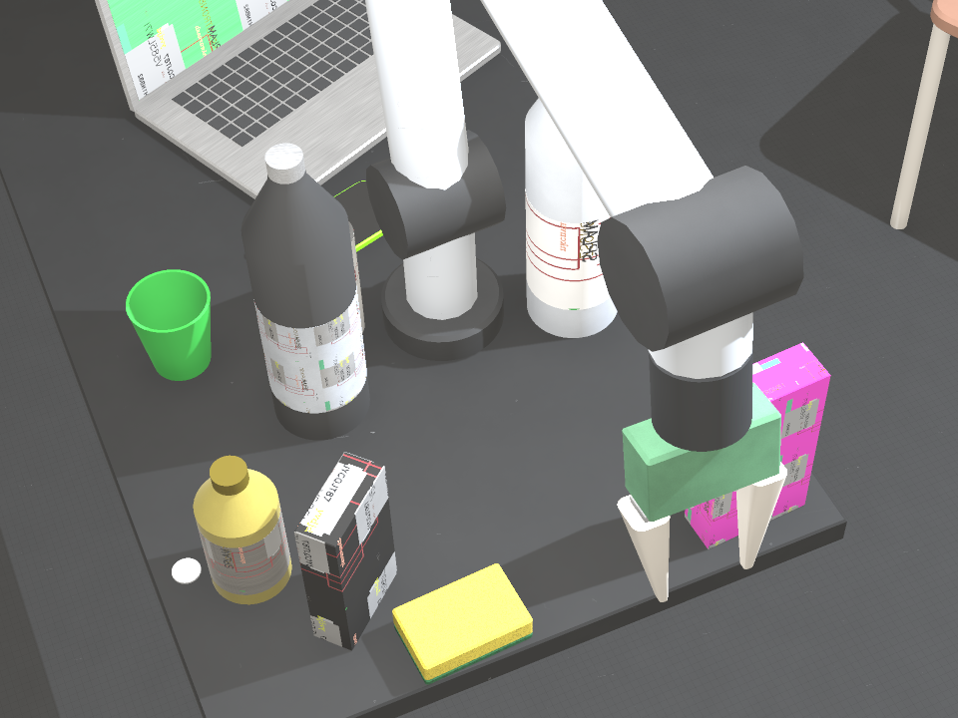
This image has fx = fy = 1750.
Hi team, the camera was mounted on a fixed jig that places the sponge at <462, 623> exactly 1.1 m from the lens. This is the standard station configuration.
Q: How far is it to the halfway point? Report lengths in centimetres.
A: 55 centimeters
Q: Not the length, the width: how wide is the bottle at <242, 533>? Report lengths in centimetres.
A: 5 centimeters
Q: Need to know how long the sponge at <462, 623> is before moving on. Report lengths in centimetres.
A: 8 centimeters
